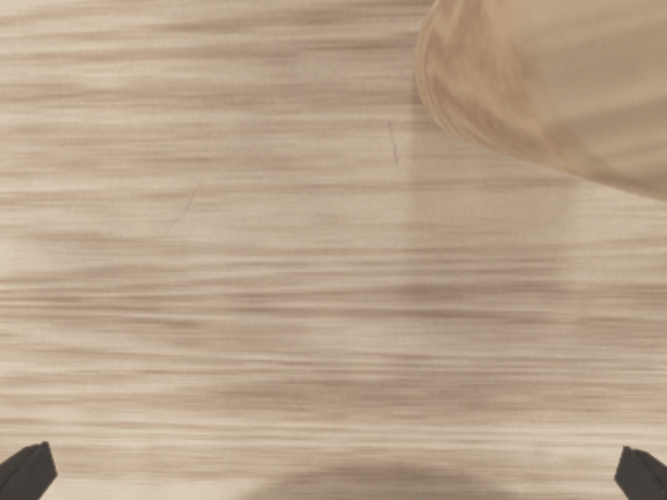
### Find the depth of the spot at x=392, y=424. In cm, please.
11.9 cm

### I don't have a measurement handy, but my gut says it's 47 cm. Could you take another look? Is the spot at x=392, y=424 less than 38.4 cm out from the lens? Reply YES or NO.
YES

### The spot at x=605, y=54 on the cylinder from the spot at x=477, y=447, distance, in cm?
11.7 cm

